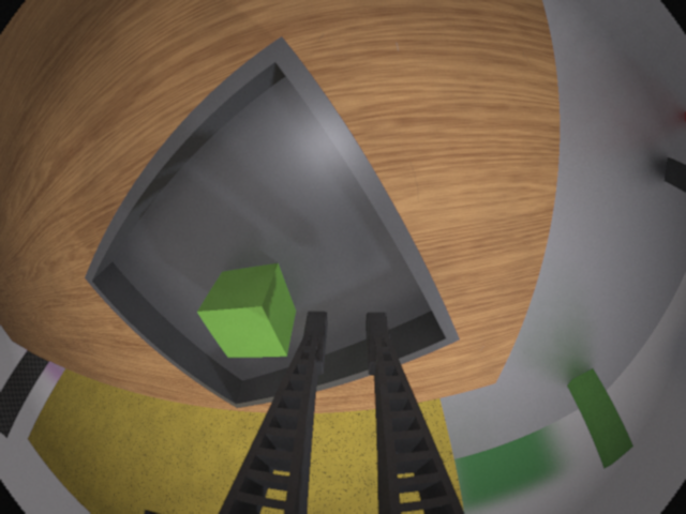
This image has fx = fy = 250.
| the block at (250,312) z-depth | 0.098 metres |
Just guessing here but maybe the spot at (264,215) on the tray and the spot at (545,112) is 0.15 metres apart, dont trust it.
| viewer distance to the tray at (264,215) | 0.11 metres |
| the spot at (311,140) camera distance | 0.094 metres |
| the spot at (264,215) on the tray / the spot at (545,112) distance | 0.147 metres |
